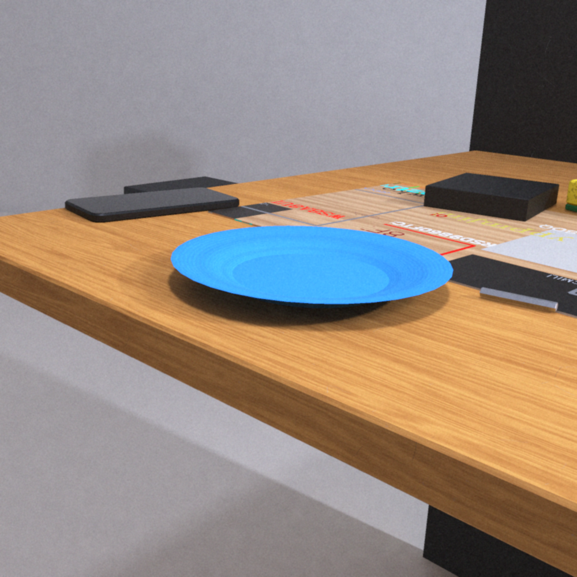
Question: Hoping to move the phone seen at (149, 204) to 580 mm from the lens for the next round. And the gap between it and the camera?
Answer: ~664 mm

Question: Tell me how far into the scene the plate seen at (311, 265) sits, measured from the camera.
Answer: ~504 mm

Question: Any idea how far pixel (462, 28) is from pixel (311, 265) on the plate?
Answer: ~3282 mm

